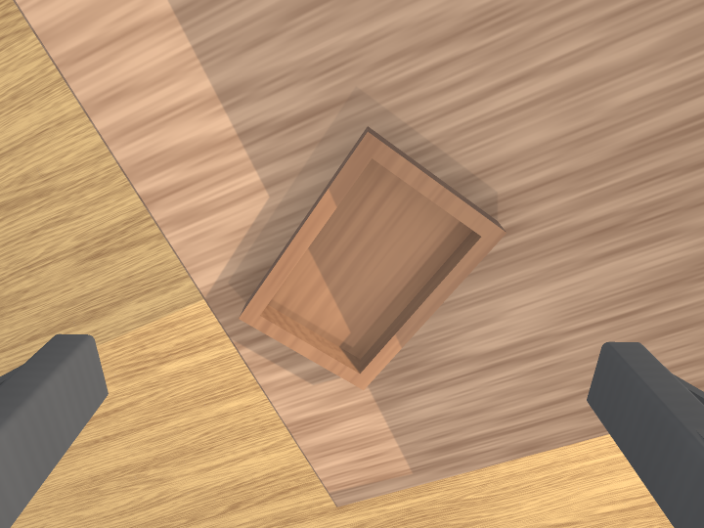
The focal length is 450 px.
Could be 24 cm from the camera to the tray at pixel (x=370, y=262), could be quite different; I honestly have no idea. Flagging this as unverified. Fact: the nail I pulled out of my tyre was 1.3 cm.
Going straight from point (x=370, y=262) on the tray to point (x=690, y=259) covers 14 cm.
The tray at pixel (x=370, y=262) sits 20 cm from the camera.
